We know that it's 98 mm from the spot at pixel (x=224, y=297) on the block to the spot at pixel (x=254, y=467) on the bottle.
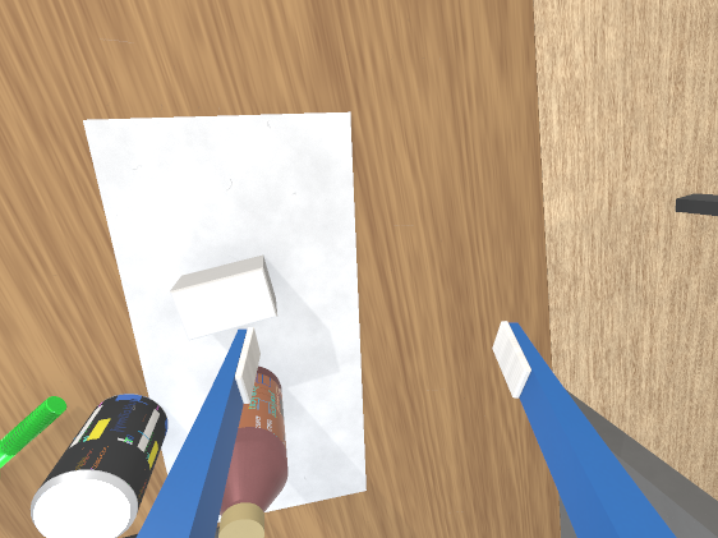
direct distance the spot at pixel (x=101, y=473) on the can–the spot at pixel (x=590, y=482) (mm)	237
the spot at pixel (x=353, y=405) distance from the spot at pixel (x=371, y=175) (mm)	188
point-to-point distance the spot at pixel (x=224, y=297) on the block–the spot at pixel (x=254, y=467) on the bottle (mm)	98
